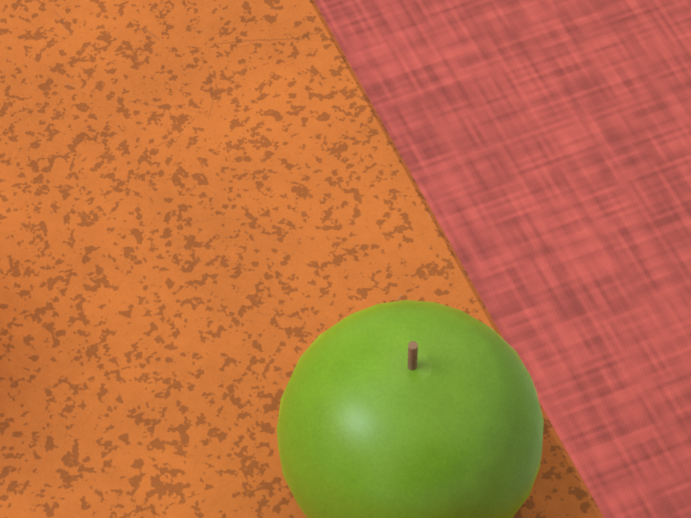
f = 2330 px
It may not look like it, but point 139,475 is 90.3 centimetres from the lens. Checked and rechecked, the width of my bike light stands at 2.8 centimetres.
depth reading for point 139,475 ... 90.3 centimetres.
